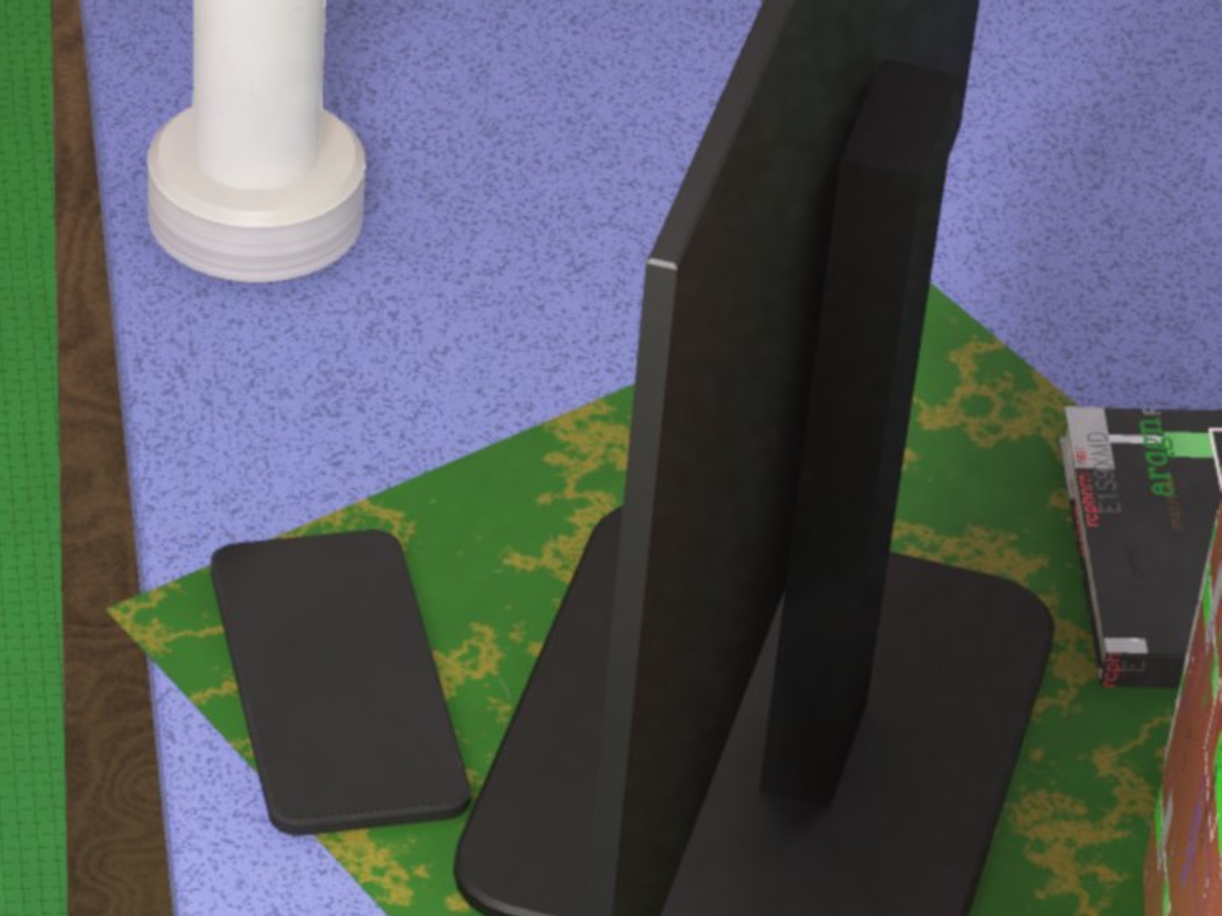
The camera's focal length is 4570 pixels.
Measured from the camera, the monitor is 1.37 metres away.
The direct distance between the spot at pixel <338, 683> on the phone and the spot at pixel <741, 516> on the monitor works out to 0.27 metres.
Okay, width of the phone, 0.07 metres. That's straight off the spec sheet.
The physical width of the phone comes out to 0.07 metres.
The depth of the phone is 1.58 metres.
